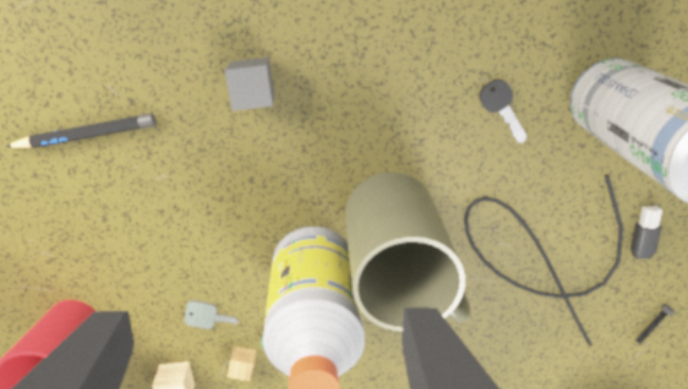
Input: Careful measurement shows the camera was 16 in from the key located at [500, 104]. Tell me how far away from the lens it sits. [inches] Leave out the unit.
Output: 16
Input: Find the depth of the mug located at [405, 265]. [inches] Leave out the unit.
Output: 16.9
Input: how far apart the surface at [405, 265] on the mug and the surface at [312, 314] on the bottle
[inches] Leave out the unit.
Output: 4.1
